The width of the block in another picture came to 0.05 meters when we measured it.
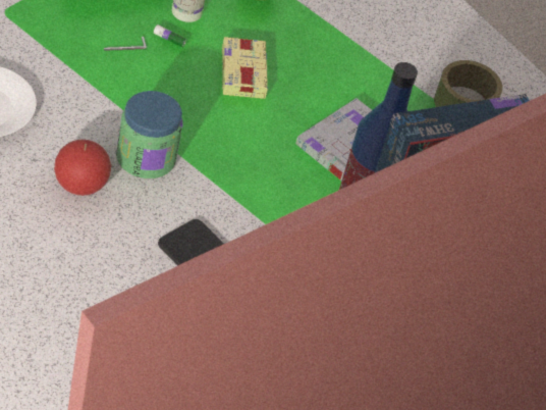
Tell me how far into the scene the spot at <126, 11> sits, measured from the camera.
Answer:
2.52 meters.
